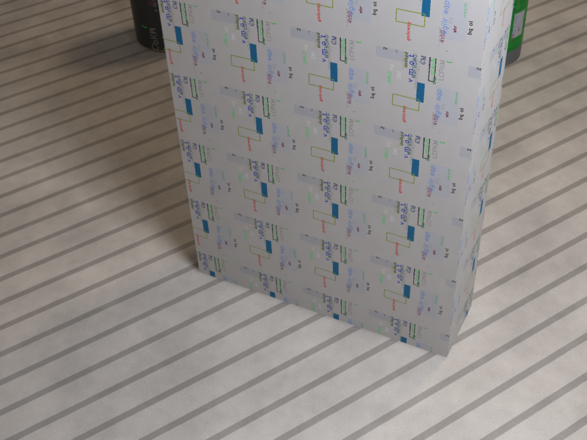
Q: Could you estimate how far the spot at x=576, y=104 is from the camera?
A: 82.7 centimetres.
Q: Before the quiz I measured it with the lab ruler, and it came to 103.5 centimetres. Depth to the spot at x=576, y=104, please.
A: 103.5 centimetres.
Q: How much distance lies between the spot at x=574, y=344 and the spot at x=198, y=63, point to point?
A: 40.2 centimetres.
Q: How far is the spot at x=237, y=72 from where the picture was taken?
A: 66.4 centimetres.
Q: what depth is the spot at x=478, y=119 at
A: 60 centimetres.
